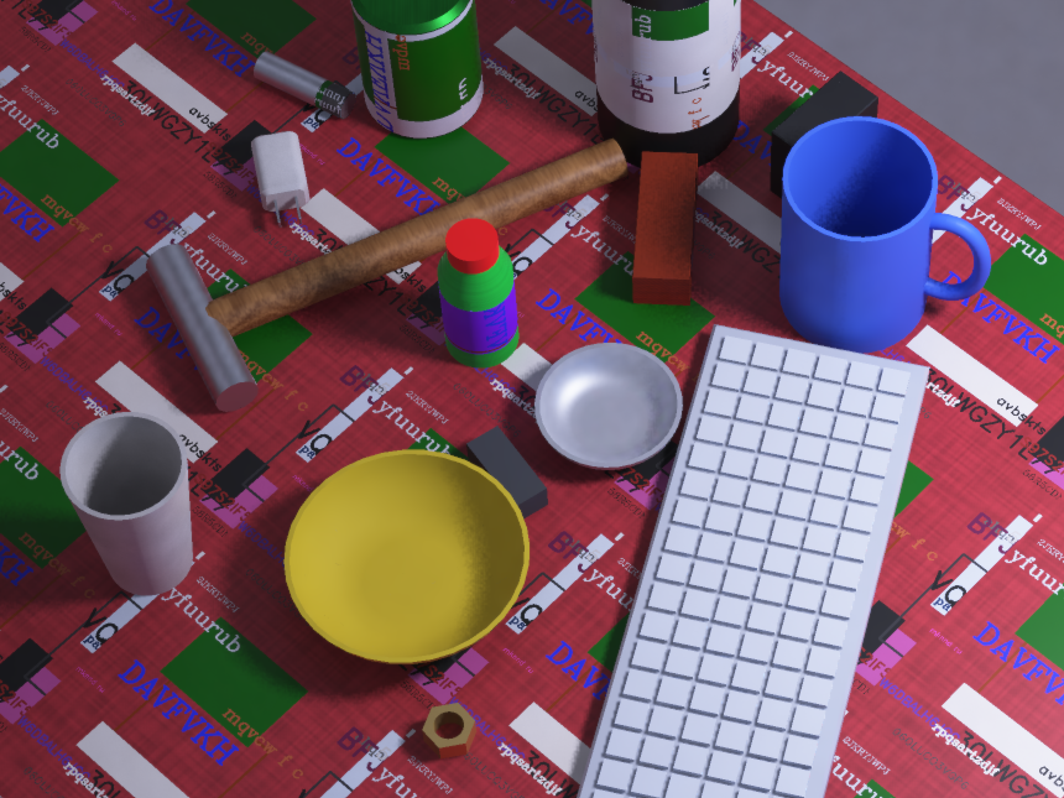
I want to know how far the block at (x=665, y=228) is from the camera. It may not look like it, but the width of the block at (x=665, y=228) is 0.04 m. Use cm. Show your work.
Physical size = 4.0 cm (from the question)
Opposite edges: (636, 226), (694, 230)
Size in the image = sqrt((694 - 636)^2 + (230 - 226)^2) = 58 px
Focal length ≈ 3360 px
Depth = focal length * physical size / size in the image = 3360 * 4.0 / 58 = 231.7 cm
